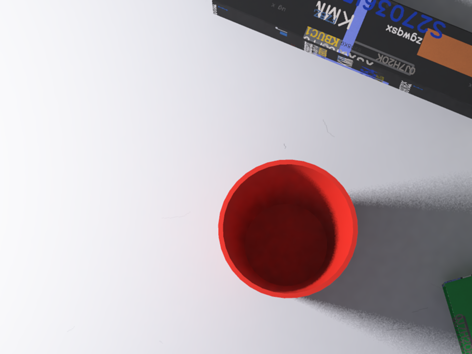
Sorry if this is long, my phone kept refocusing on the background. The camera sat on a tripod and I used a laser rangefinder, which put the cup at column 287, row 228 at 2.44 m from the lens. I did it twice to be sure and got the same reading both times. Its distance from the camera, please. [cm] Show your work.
Depth = 244.0 cm (from the question)
No estimate is needed, so the answer is 244.0 cm.
